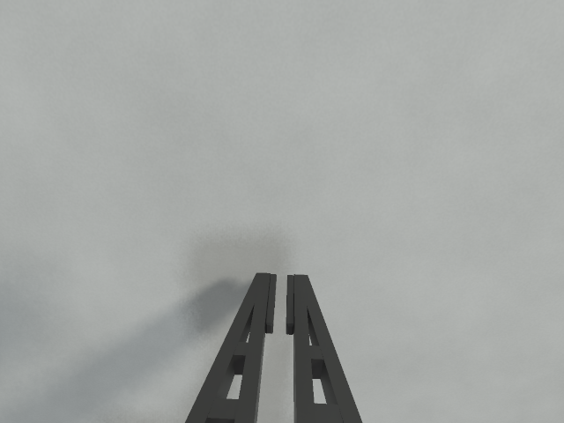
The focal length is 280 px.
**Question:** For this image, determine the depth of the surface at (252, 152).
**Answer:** 8.7cm

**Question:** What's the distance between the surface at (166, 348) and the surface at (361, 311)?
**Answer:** 8.8cm

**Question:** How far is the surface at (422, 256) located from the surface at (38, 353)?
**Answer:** 17.4cm

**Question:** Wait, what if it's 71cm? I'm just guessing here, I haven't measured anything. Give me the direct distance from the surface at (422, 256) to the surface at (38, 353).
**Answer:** 17.4cm

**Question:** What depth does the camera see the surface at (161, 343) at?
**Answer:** 12.6cm

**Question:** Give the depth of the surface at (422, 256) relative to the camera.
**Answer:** 10.1cm

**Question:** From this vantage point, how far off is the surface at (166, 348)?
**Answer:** 12.7cm

